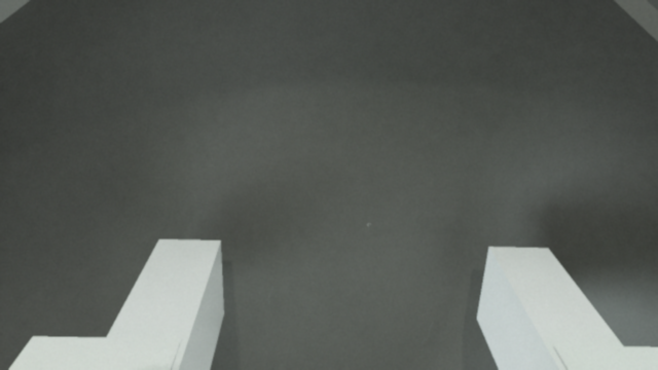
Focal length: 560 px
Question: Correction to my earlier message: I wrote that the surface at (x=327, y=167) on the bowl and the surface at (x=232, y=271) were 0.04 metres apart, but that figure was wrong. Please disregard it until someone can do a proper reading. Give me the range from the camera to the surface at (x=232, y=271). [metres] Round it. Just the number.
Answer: 0.13

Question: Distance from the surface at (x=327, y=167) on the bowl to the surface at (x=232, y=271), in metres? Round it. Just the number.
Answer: 0.03

